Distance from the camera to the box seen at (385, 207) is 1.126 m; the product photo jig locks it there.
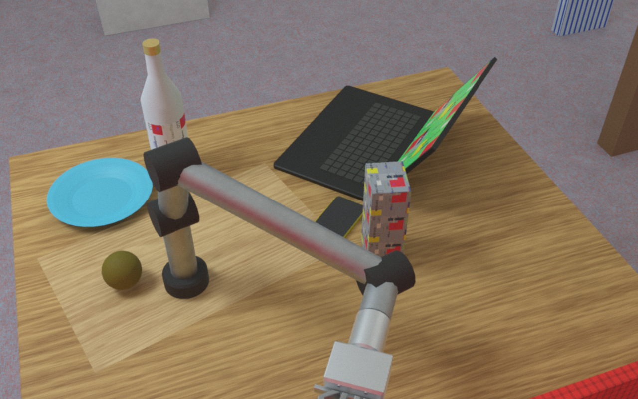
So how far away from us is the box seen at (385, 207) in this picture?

1.126 m.

